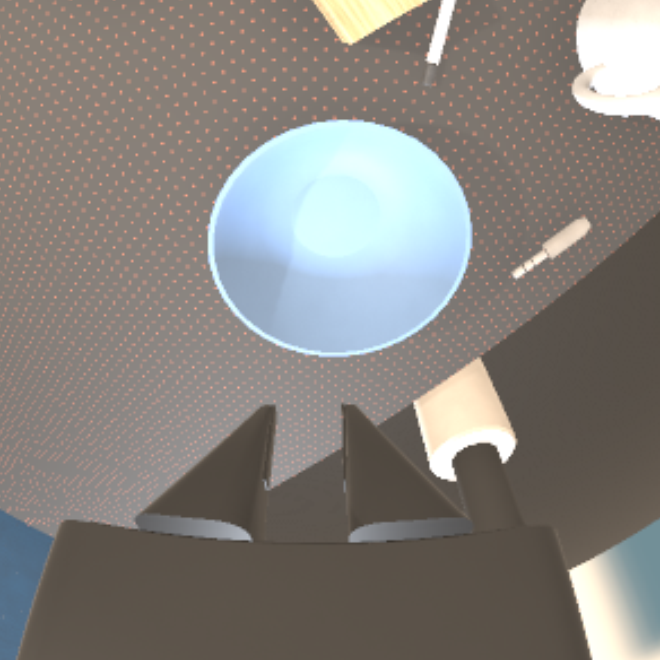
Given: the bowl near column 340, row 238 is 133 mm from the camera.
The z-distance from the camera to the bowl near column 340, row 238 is 133 mm.
